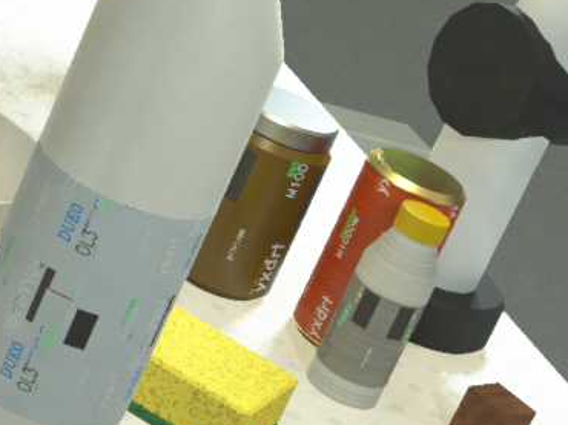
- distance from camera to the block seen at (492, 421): 1.22 m.
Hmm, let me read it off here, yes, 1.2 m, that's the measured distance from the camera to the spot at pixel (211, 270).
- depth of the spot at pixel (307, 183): 1.19 m.
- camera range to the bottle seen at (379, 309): 1.13 m.
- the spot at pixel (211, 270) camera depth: 1.2 m.
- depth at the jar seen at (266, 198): 1.18 m.
